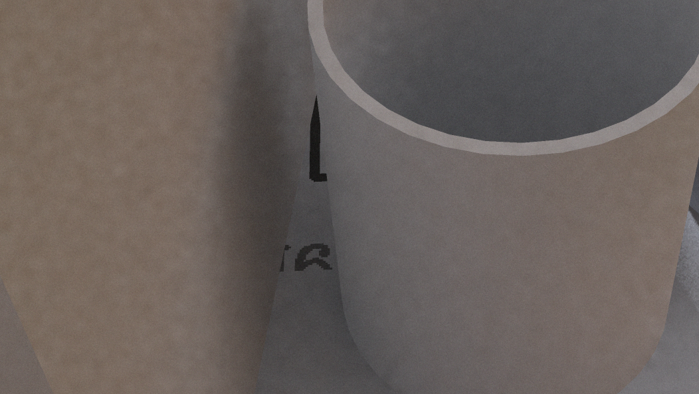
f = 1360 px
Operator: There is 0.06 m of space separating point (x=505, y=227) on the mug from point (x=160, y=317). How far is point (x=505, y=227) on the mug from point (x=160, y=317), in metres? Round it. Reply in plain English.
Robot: 0.06 m
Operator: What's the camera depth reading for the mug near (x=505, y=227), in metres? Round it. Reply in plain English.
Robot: It's 0.23 m away.
